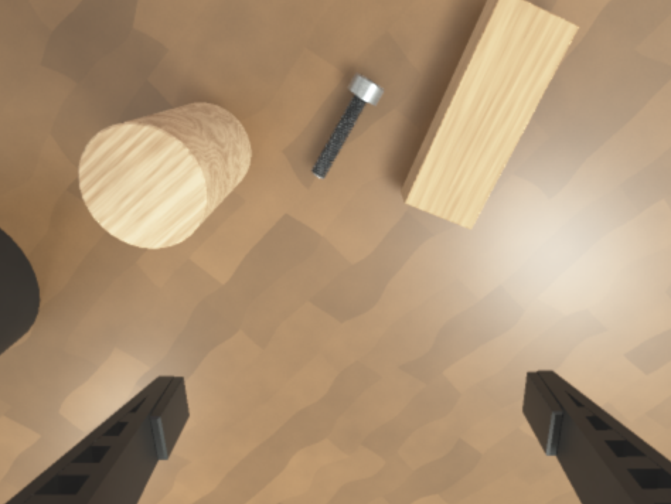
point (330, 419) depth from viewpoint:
300 millimeters
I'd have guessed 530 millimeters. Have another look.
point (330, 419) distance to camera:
300 millimeters
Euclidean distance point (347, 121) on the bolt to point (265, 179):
52 millimeters
